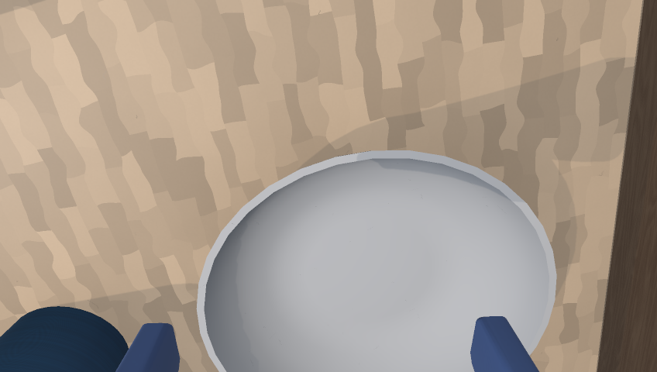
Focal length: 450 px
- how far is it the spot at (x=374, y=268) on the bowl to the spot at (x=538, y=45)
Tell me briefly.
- 0.12 m or so.
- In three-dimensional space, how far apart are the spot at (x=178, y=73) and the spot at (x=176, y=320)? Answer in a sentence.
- It comes to 0.127 m.
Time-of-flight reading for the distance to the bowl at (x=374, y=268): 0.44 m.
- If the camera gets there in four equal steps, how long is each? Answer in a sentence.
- It works out to 0.11 m.
